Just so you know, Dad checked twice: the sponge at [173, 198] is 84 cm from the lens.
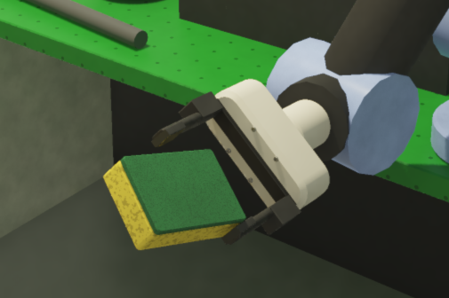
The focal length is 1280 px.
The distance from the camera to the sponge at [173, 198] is 84 cm.
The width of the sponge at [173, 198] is 6 cm.
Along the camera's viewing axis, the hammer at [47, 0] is 141 cm out.
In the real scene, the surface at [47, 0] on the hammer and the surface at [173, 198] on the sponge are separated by 61 cm, point to point.
